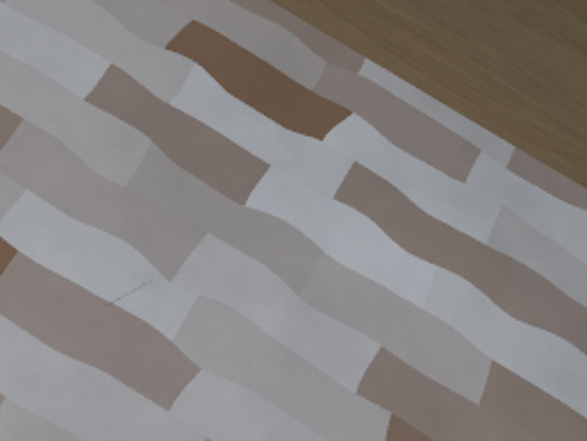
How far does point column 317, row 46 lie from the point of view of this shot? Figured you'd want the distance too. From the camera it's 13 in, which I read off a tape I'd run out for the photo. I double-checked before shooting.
13 in
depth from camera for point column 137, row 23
11.7 in
